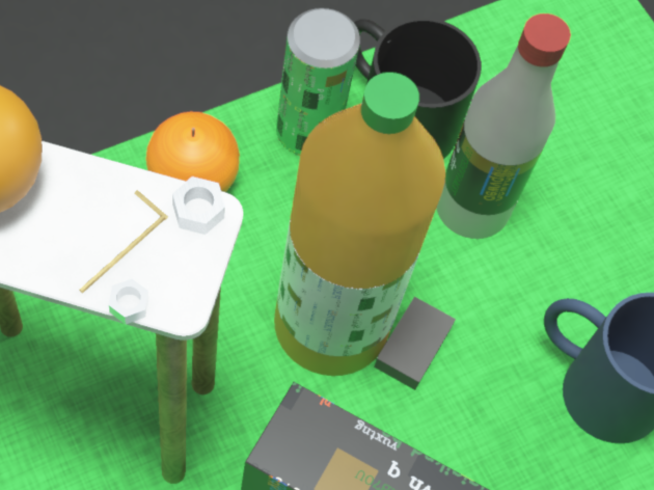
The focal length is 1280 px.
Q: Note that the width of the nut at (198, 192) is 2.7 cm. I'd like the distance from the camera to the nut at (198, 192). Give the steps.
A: True size = 2.7 cm (your figure)
Opposite edges: (174, 212), (222, 198)
Size in pixels = √((222 − 174)² + (212 − 198)²) = 50 px
Distance = focal length × true size ÷ size in pixels = 1280 × 2.7 ÷ 50 = 69.1 cm
